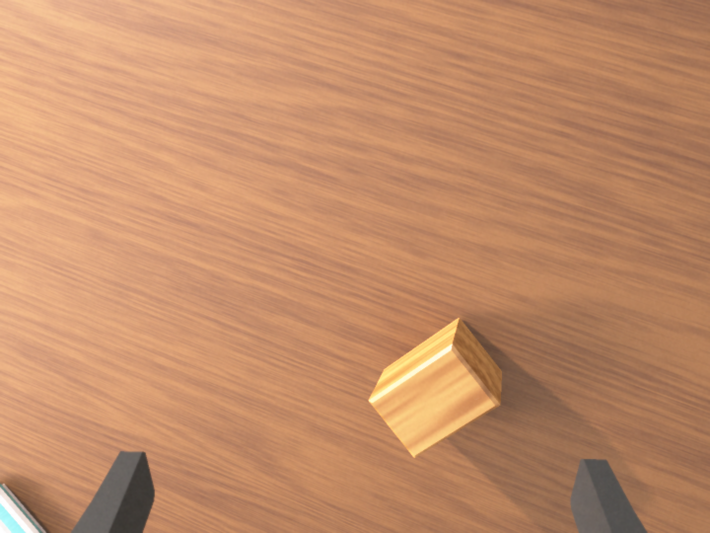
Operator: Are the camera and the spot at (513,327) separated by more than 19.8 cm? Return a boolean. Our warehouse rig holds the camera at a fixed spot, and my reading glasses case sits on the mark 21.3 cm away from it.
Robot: true
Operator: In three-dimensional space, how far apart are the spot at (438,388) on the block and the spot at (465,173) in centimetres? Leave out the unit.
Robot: 8.9
